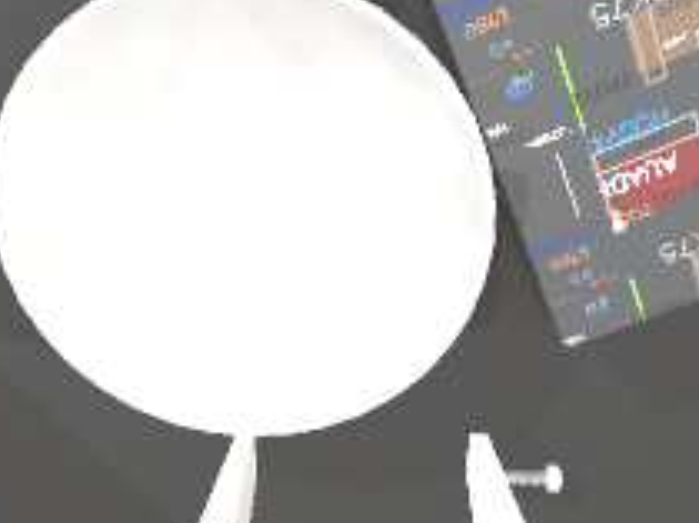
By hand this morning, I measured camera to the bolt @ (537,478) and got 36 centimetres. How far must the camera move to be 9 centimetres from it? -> 27 centimetres
